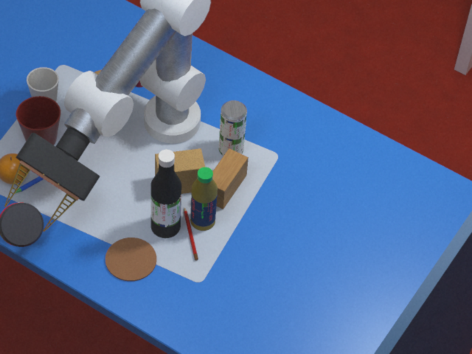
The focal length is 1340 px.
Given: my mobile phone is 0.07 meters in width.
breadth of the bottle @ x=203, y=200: 0.05 meters
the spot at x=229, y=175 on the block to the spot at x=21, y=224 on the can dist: 0.43 meters
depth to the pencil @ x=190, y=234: 2.69 meters
